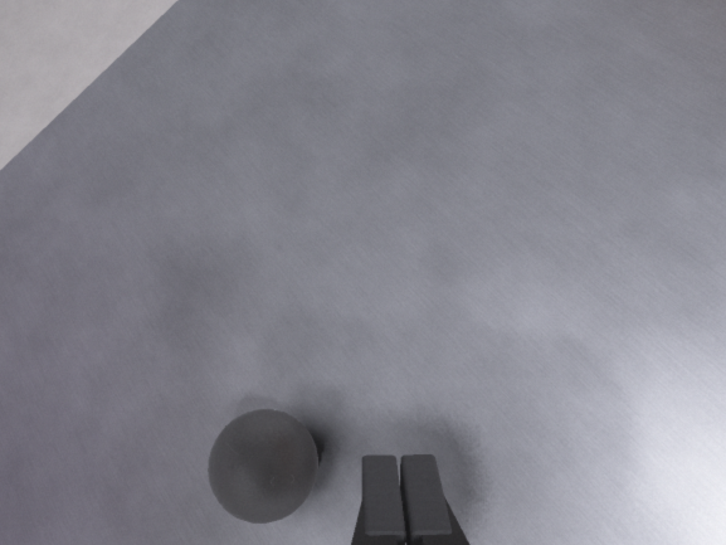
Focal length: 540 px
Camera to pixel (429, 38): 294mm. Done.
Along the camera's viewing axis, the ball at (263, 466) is 204mm out.
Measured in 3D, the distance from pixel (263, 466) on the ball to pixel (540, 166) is 178mm.
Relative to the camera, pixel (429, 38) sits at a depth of 294mm.
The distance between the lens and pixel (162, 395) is 275mm.
